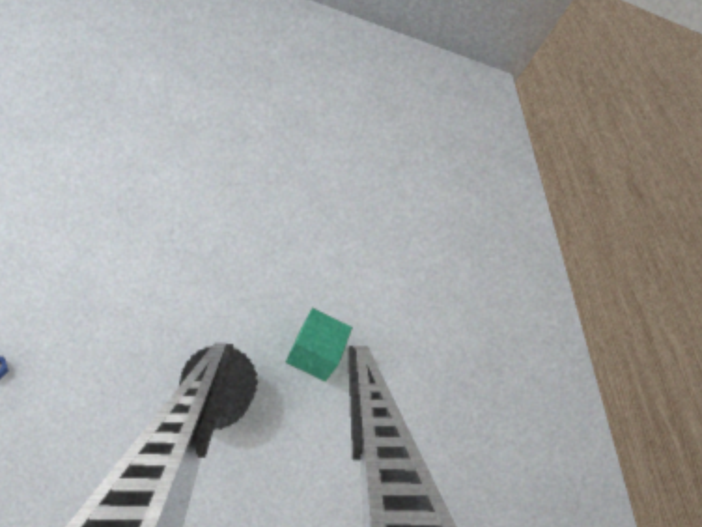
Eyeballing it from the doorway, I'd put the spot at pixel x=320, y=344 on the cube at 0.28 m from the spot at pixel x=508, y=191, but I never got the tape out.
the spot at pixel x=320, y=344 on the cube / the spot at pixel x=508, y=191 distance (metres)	0.334
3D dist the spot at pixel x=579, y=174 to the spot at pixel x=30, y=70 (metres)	2.404
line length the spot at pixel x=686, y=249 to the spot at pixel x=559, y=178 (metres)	0.67
